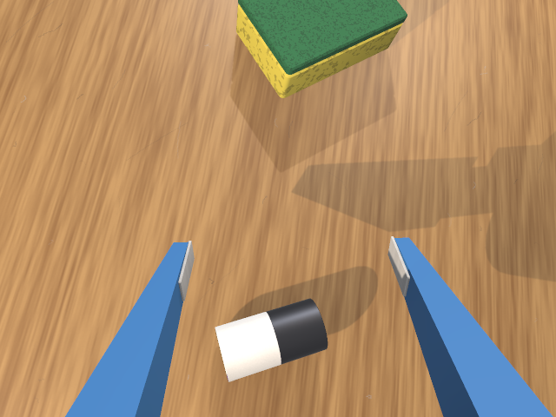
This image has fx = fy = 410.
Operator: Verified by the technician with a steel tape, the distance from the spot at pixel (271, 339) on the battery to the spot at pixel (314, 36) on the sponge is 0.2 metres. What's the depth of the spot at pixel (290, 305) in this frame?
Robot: 0.246 metres
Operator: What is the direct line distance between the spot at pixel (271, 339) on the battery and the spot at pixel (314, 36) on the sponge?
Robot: 0.2 metres
